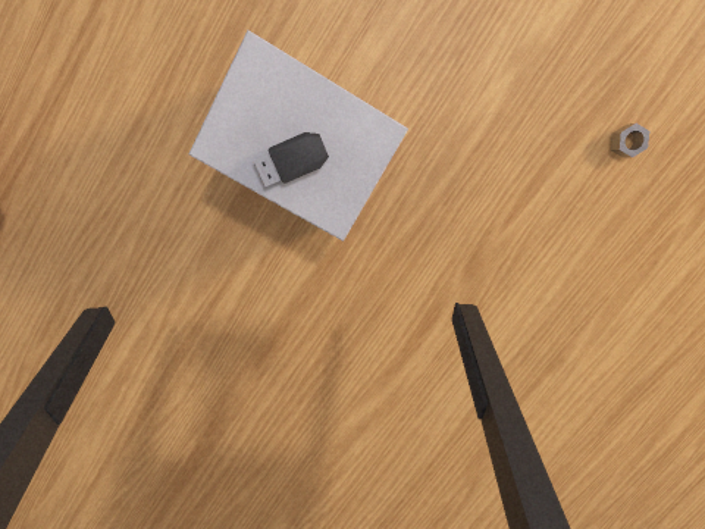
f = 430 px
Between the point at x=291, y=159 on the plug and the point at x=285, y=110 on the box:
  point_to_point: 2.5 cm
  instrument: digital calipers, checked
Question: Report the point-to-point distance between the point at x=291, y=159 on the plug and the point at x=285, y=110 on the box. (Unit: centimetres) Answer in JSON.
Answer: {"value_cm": 2.5}

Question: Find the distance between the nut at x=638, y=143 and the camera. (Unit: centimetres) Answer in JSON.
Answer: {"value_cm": 29.5}

